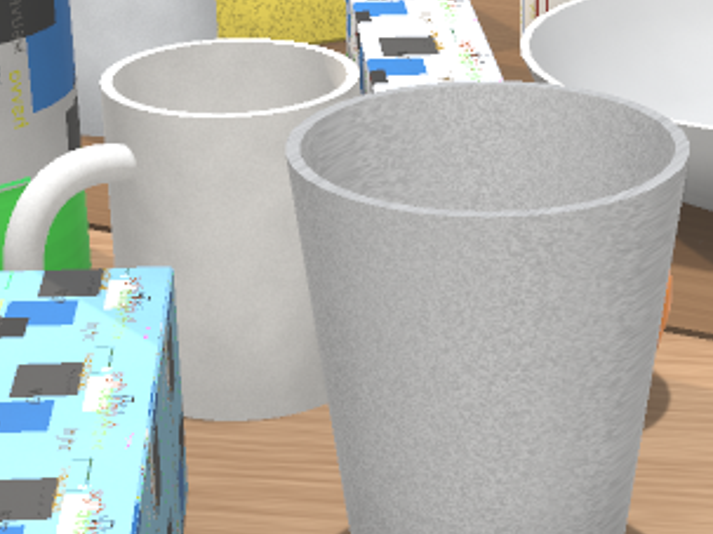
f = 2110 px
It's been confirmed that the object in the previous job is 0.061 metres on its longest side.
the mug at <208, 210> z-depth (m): 0.536
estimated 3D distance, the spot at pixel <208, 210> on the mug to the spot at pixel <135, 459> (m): 0.135
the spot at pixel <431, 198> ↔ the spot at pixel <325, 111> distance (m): 0.037
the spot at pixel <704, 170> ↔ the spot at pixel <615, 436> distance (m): 0.212
